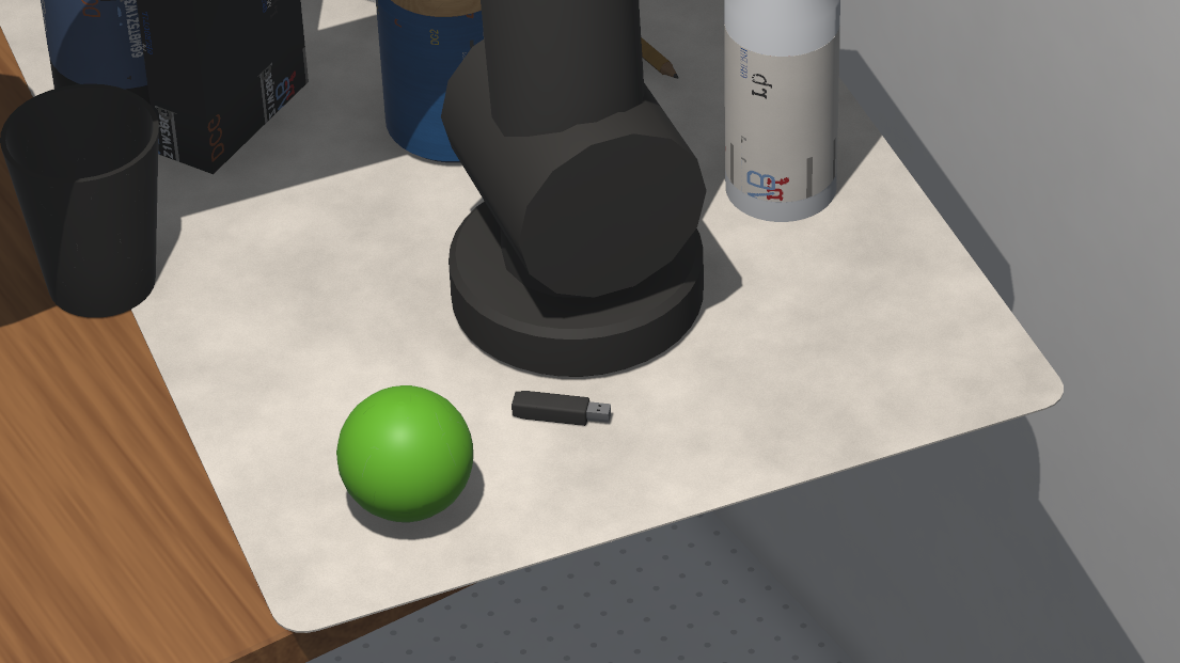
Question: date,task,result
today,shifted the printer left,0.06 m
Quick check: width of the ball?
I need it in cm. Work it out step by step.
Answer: Depth ≈ 190.4 cm
Edge pixels: (343, 484), (466, 423)
Span in the image = √((466 - 343)² + (484 - 423)²) = 137 px
Focal length ≈ 3710 px
True span = depth · span in the image / focal length = 190.4 · 137 / 3710 = 7.0 cm
